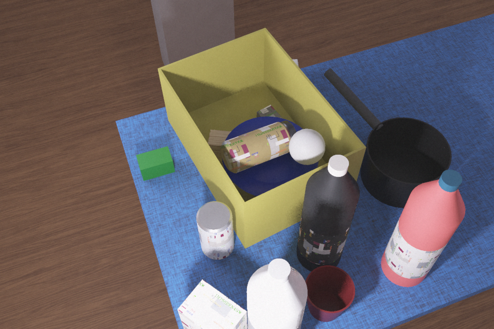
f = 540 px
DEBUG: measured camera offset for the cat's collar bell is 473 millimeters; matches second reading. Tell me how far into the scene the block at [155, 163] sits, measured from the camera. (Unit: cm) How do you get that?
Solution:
True span ≈ 6.9 cm
Opposite edges: (140, 167), (171, 158)
Apparent span = √((171 - 140)² + (167 - 158)²) = 32 px
Depth = focal length · true span / apparent span = 540 · 6.9 / 32 = 116.4 cm
